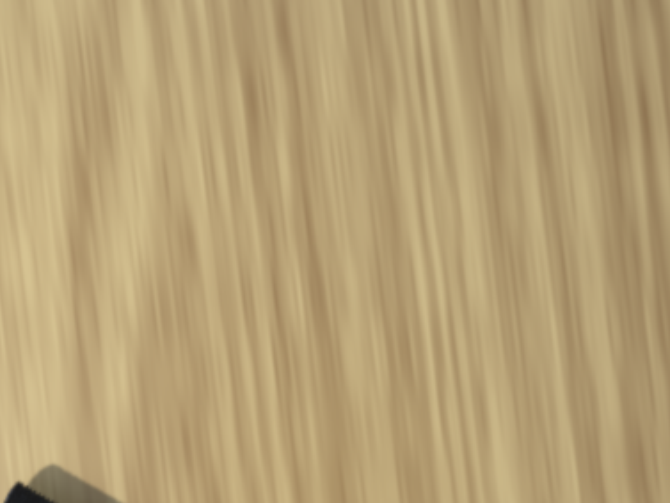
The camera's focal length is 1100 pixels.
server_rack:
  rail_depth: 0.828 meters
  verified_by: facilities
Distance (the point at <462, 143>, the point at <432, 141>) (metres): 0.007
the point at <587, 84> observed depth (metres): 0.275
